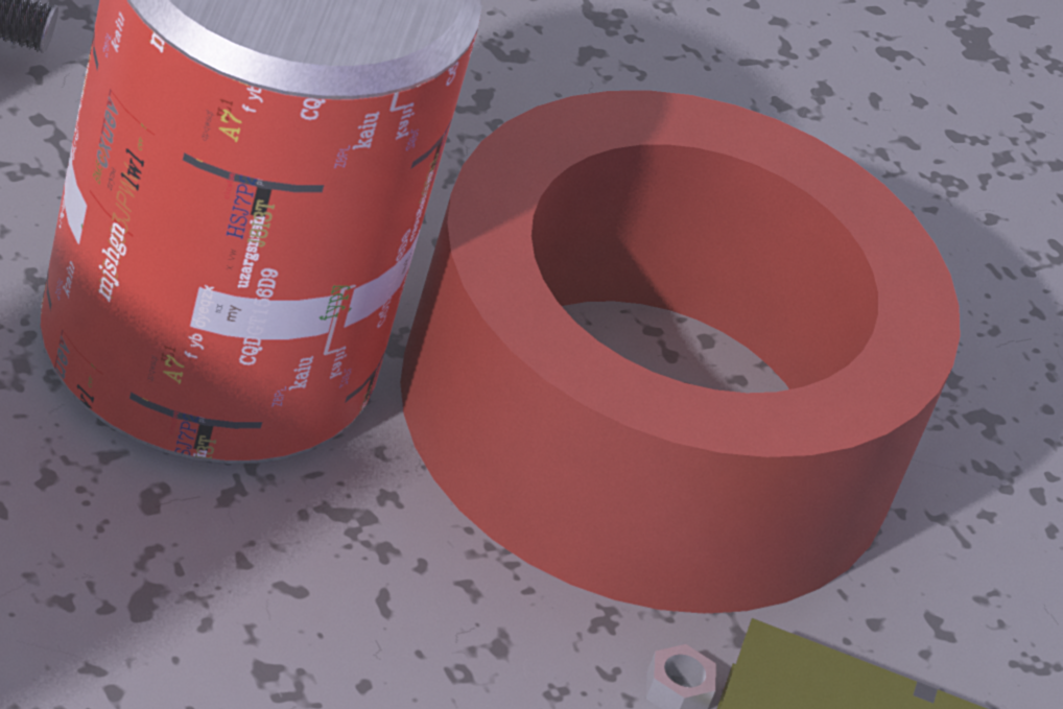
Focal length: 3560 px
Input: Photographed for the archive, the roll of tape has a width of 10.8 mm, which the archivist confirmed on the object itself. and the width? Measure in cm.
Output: I think there's been a mix-up: it looks like 10.8cm, not 10.8 mm.
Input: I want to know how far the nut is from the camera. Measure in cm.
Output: Maybe 73.1cm.
